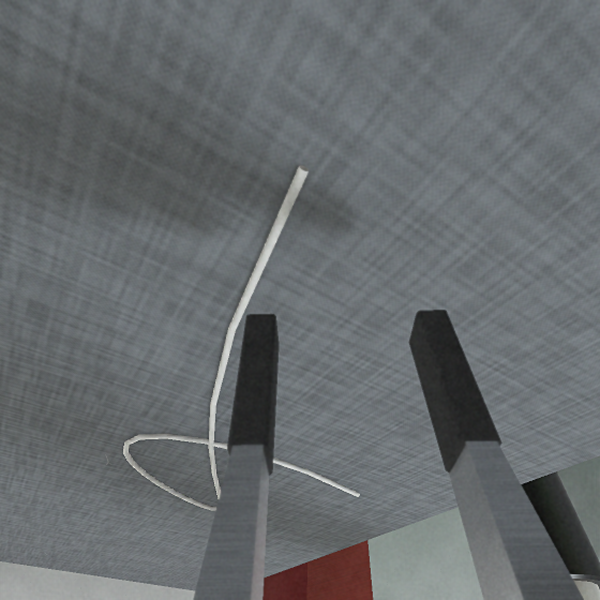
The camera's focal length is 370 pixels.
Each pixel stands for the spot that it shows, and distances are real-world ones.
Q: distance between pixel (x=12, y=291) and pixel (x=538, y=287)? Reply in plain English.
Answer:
Somewhere around 8.4 in.
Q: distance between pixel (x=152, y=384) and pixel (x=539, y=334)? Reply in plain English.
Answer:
I'd say 7.4 in.
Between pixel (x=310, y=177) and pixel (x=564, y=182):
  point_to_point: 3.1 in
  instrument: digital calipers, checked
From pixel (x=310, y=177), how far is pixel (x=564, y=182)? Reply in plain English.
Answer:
Using the given value, 3.1 in.
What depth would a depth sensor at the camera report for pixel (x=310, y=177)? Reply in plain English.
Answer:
4.6 in.
